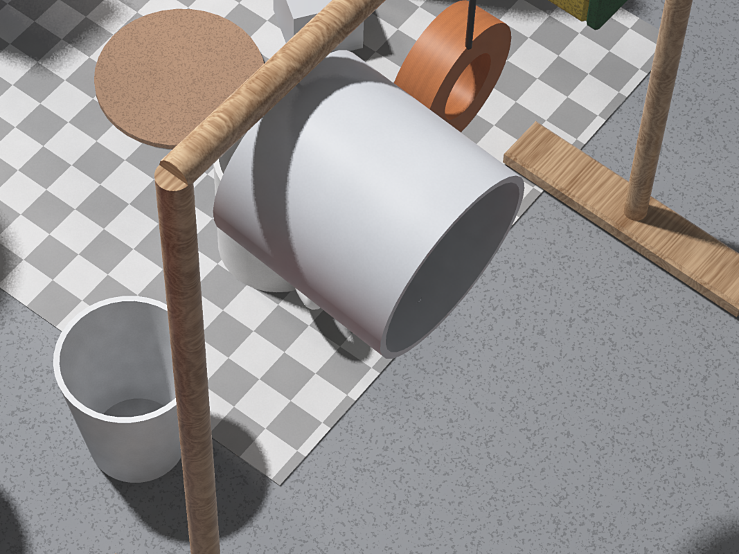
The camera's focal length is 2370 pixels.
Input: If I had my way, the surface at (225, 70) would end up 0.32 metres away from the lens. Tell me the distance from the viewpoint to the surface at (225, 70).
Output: 1.371 metres
